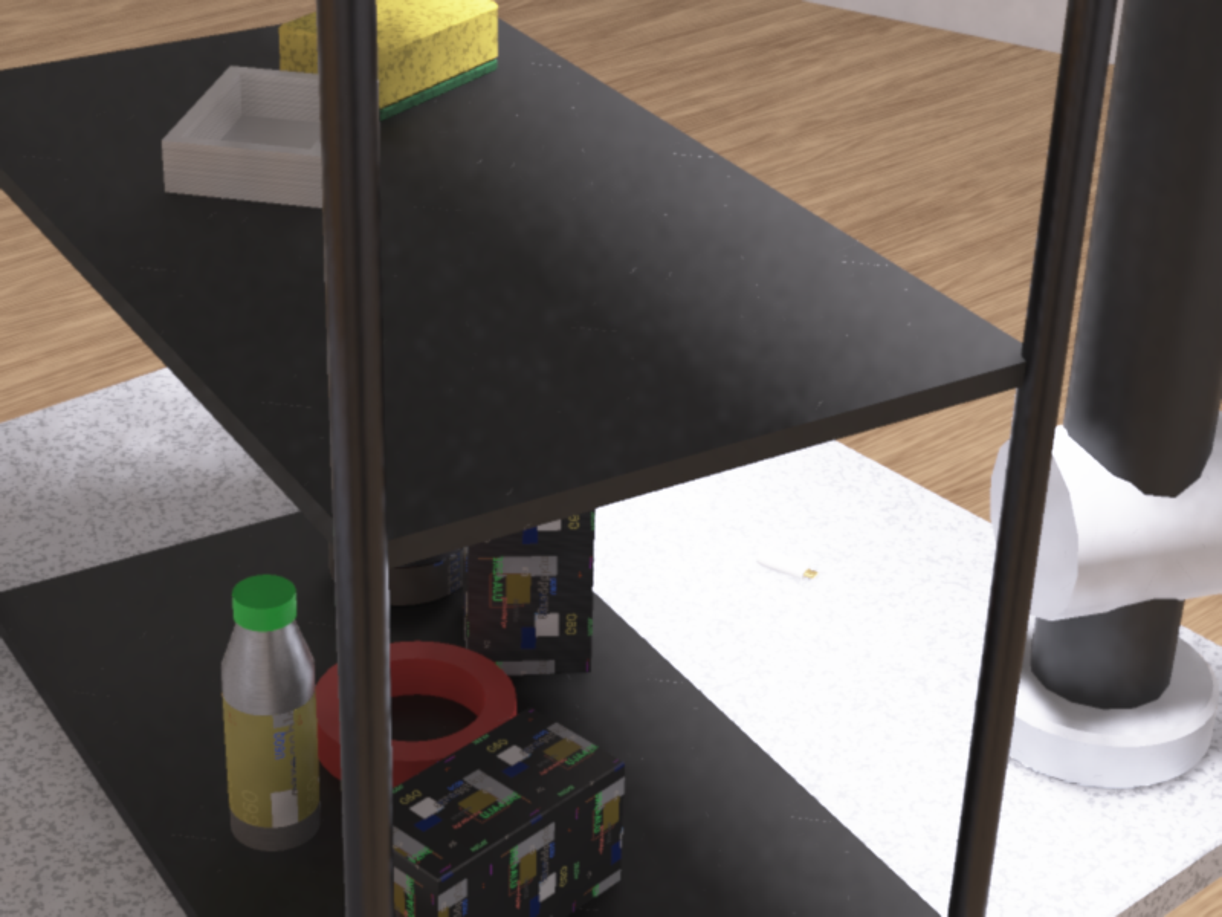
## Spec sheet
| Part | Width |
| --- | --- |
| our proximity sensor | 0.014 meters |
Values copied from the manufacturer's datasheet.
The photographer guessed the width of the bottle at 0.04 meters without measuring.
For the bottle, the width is 0.044 meters.
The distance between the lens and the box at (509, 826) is 1.083 meters.
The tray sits 1.172 meters from the camera.
